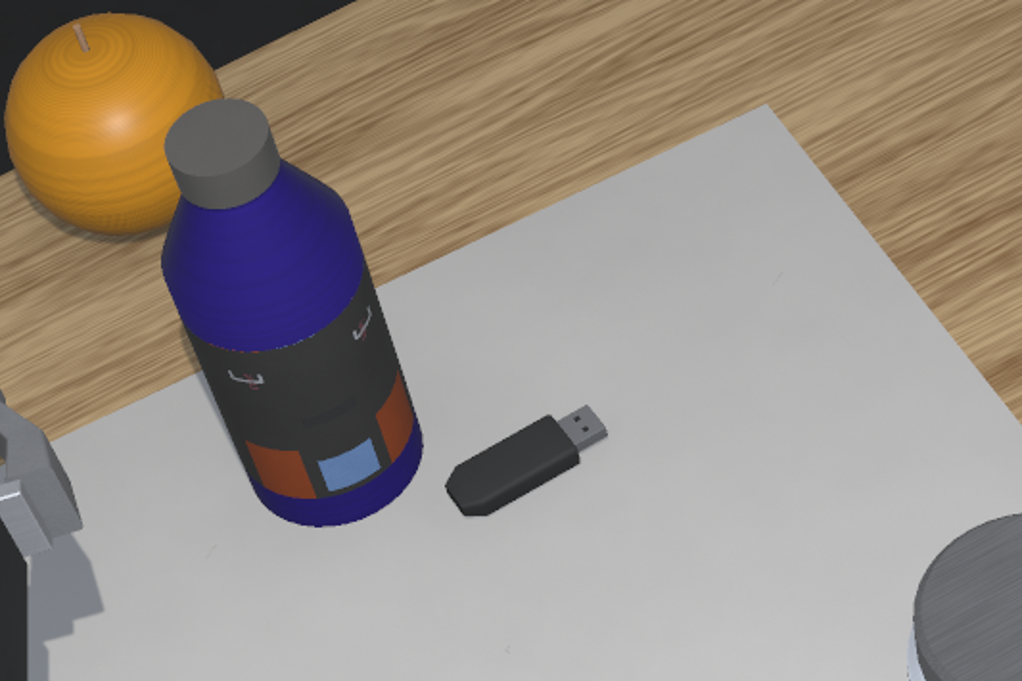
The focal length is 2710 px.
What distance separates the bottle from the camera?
78 cm

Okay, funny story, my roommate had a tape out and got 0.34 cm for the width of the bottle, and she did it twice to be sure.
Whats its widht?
I think there's been a mix-up: it looks like 5.6 cm, not 0.34 cm.

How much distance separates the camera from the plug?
84.9 cm

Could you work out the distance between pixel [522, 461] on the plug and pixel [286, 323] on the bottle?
10.2 cm

